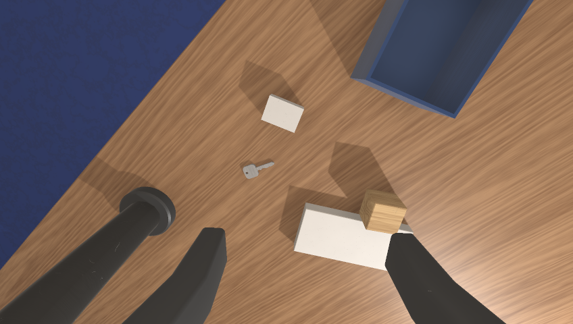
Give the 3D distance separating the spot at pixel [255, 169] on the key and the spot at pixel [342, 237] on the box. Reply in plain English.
The distance from the spot at pixel [255, 169] on the key to the spot at pixel [342, 237] on the box is 184 mm.

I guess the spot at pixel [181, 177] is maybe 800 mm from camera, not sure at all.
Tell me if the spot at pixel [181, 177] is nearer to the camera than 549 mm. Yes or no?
yes

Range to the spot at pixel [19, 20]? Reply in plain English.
The distance from the camera to the spot at pixel [19, 20] is 1123 mm.

